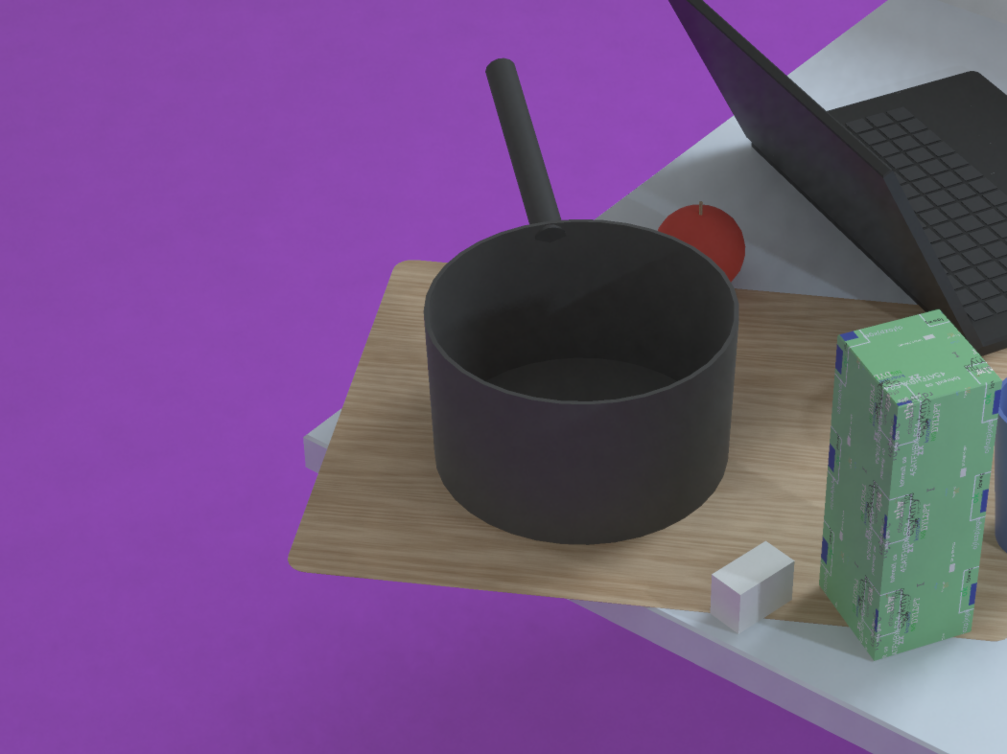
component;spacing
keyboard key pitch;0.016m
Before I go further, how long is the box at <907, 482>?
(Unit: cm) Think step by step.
Depth ~ 153.3 cm
Edge pixels: (897, 653), (923, 313)
Apparent size = sqrt((923 - 897)**2 + (653 - 313)**2) = 341 px
Focal length ~ 2600 px
Real size = depth * apparent size / focal length = 153.3 * 341 / 2600 = 20.1 cm
